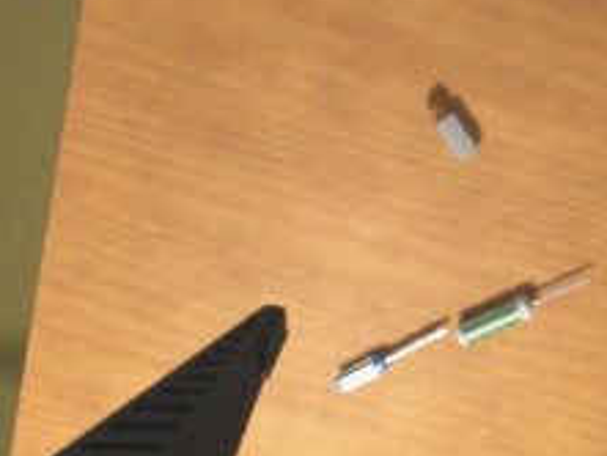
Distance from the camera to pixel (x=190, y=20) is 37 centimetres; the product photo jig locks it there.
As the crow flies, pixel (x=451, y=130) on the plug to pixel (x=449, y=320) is 14 centimetres.
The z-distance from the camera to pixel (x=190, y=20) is 37 centimetres.
